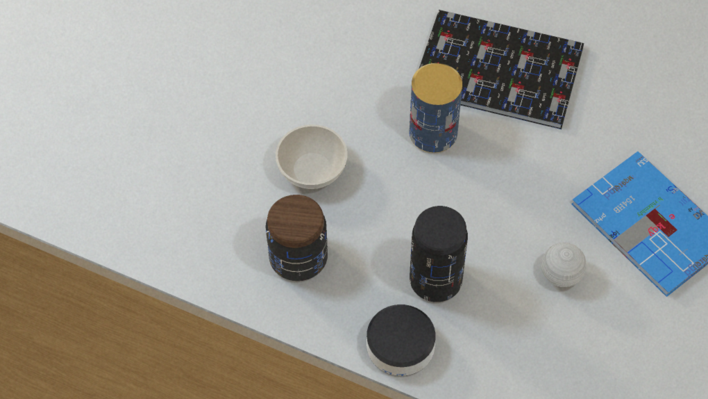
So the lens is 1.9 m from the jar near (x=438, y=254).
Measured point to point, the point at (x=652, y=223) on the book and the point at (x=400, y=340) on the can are 0.42 m apart.
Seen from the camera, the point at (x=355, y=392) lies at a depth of 2.75 m.
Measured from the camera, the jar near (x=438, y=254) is 1.9 m away.
